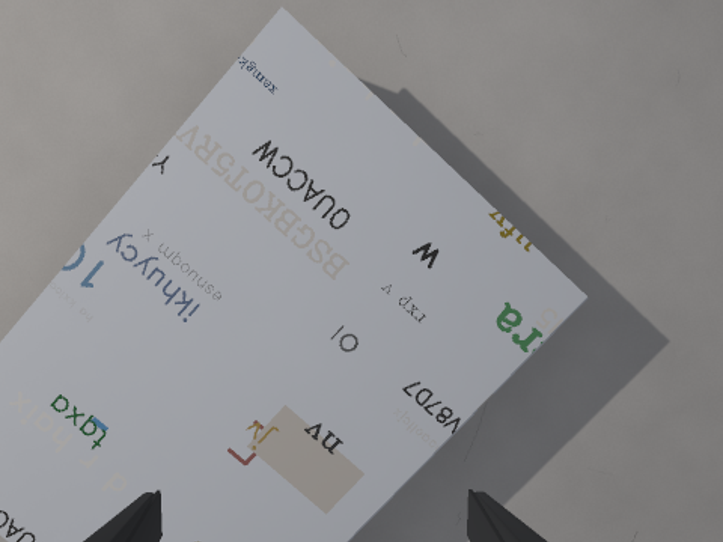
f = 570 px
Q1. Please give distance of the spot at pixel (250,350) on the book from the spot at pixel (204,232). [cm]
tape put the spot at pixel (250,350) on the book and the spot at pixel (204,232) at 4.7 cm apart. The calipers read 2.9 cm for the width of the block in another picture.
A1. 4.7 cm

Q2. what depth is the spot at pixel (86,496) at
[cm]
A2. 21.1 cm

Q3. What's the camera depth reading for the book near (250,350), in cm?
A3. 21.1 cm

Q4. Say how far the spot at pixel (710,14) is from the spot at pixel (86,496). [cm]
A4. 32 cm

